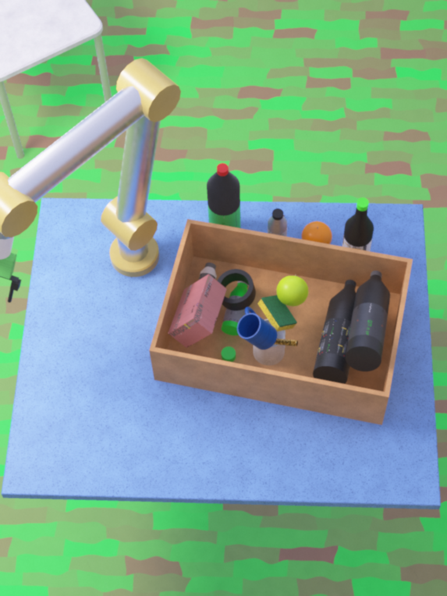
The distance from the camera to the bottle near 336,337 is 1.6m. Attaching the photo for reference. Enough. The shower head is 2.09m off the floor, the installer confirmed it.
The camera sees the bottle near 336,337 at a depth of 1.6m.
